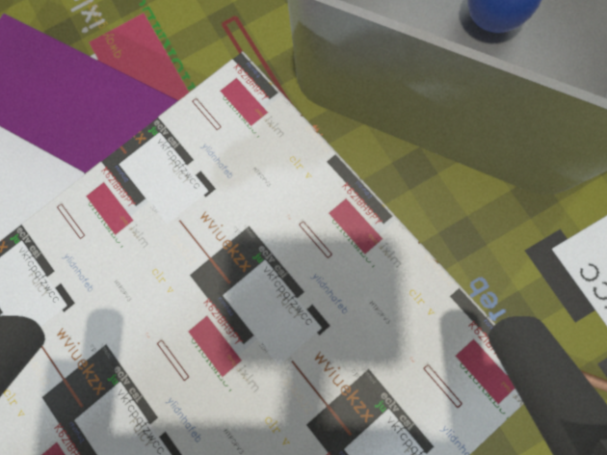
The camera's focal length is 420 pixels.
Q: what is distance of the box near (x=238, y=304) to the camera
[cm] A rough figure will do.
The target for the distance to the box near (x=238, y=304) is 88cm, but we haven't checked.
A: Roughly 14cm from the viewpoint.
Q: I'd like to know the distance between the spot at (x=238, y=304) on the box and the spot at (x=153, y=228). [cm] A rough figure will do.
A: Just about 4cm.
